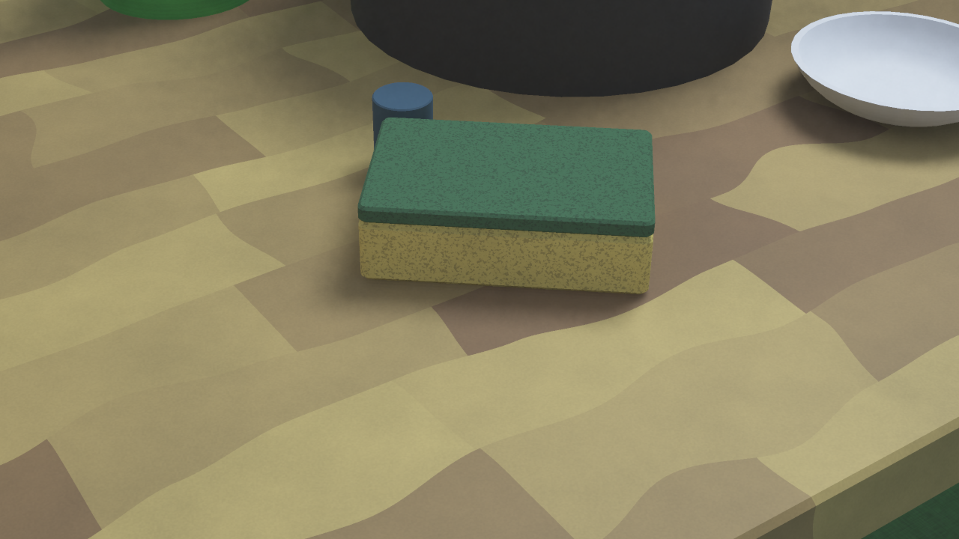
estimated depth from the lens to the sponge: 447 millimetres
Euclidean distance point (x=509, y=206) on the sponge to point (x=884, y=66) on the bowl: 225 millimetres
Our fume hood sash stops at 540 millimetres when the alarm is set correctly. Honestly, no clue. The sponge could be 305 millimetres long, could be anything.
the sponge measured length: 95 millimetres
